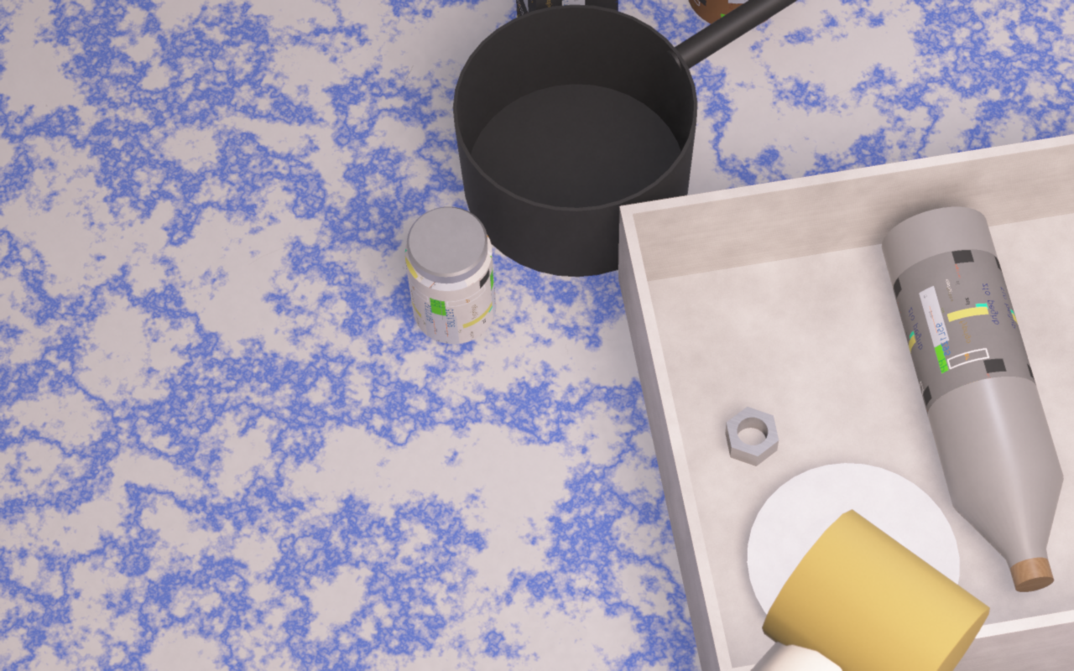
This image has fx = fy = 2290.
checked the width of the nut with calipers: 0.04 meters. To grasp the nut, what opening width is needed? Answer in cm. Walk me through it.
Physical span = 4.0 cm (given)
No estimate is needed, so the answer is 4.0 cm.
